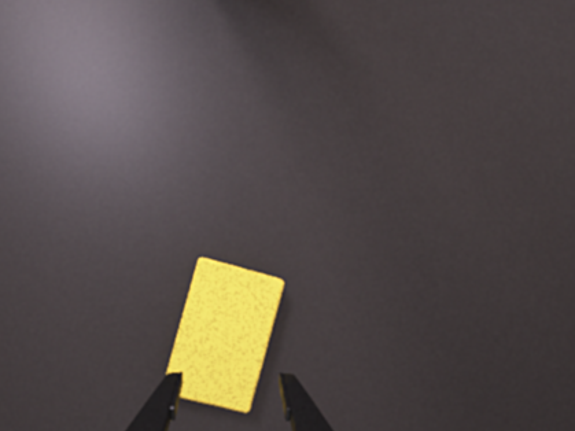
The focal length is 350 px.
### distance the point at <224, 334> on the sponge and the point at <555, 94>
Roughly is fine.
15 inches

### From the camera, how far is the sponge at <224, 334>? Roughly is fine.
10 inches

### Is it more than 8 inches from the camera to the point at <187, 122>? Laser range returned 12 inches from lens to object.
yes

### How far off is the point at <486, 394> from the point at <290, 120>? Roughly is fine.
12 inches

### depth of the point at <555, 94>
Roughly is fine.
16 inches

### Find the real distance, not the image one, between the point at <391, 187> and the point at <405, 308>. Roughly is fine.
4 inches

